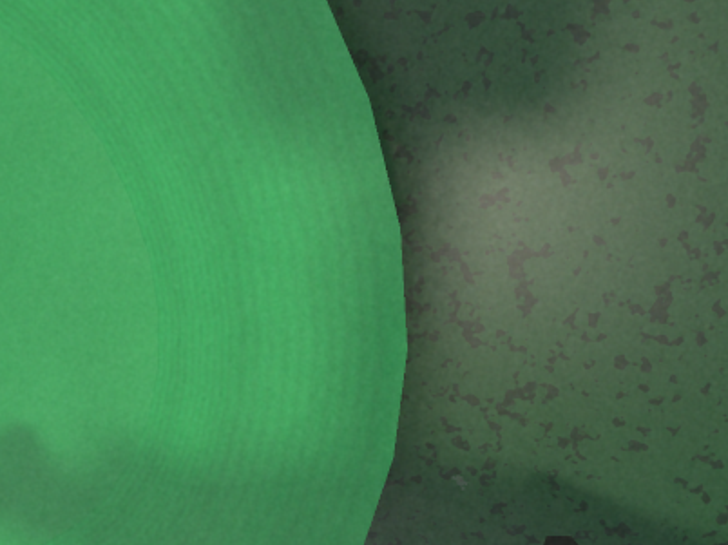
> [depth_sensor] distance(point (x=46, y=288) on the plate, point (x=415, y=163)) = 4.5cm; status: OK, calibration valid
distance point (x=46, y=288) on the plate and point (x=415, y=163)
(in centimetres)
4.5 centimeters
